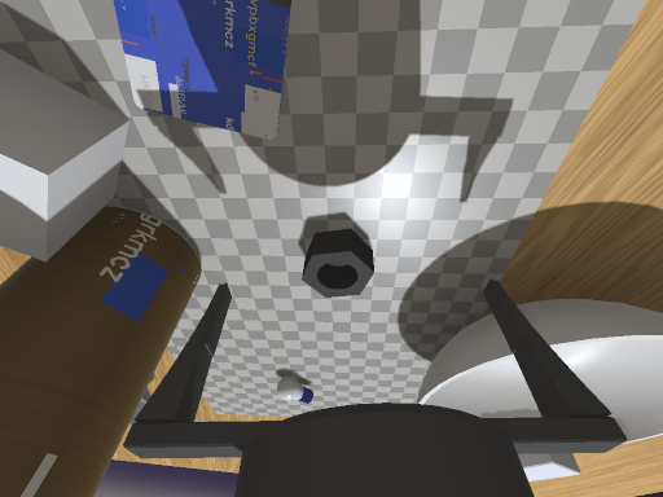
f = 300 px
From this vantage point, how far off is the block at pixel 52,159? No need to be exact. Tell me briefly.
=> It's about 9 cm away.
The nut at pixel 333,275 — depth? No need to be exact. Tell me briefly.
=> It's 16 cm away.
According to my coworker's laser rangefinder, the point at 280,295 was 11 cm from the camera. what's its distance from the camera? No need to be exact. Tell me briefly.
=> The depth is 11 cm.
